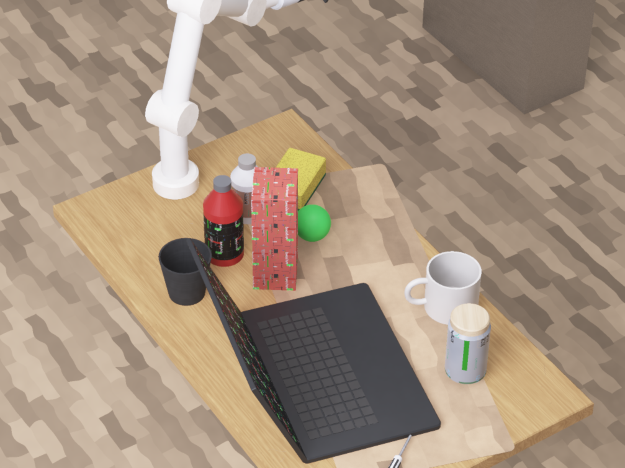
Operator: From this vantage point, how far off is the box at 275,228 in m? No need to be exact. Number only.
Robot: 3
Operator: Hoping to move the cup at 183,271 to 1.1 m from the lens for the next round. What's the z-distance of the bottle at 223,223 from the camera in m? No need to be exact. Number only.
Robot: 3.1
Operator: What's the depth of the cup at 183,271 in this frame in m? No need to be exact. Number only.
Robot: 3.1
